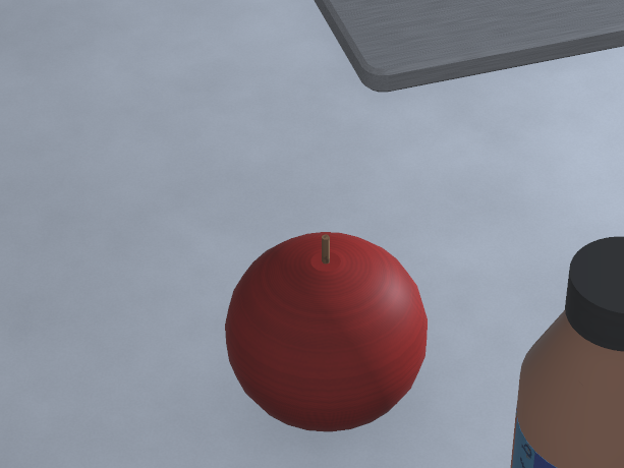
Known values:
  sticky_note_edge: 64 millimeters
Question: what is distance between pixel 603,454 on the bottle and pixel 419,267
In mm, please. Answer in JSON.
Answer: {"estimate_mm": 198}

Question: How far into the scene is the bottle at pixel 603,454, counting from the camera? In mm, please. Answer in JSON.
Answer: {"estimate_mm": 437}

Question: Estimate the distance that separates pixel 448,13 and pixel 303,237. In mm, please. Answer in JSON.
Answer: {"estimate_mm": 217}

